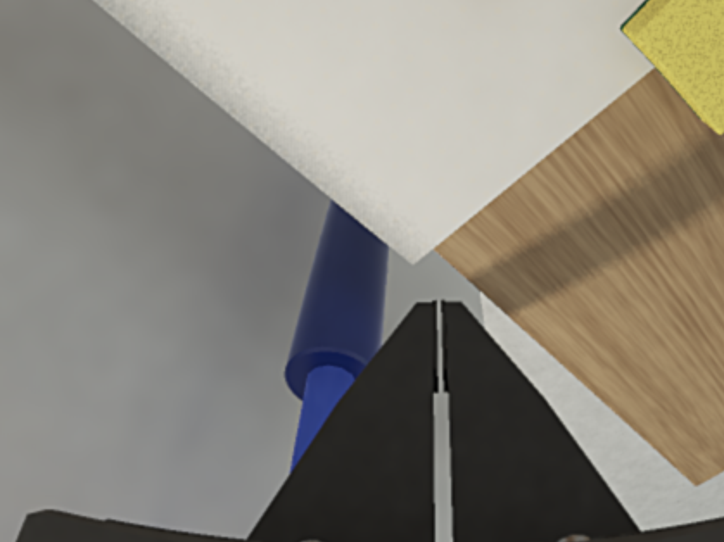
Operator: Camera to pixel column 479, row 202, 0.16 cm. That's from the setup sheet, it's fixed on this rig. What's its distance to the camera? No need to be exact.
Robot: That 0.16 cm doesn't fit this picture. I'd estimate 40 cm.
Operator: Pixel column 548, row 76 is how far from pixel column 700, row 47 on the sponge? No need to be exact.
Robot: 11 cm.
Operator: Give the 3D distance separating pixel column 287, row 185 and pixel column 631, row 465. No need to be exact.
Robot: 195 cm.
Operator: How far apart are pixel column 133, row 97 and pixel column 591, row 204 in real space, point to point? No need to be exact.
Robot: 73 cm.
